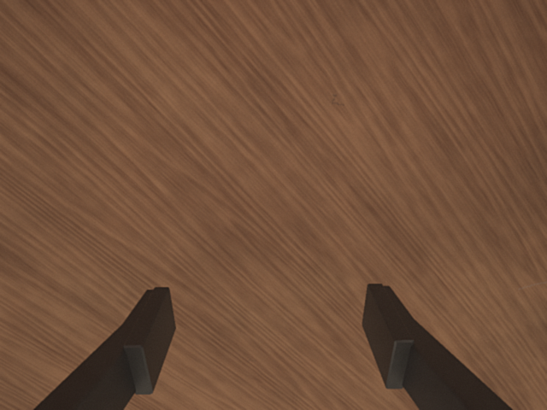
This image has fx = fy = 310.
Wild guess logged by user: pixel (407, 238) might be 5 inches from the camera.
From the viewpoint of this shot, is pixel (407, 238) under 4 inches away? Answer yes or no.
no
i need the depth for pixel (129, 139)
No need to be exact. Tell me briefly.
Roughly 5 inches.
